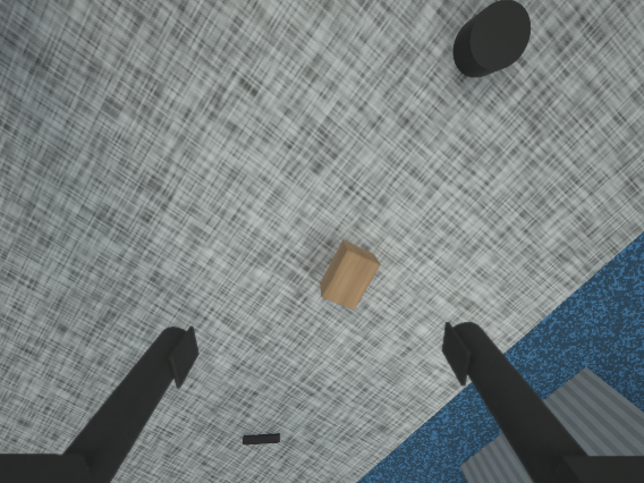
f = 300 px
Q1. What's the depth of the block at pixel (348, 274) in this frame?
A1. 22.3 centimeters.

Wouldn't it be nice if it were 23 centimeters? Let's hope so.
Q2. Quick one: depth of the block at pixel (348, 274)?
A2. 22.3 centimeters.

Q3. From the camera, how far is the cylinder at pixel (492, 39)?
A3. 18.5 centimeters.

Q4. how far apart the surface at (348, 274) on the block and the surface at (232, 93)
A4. 15.2 centimeters.

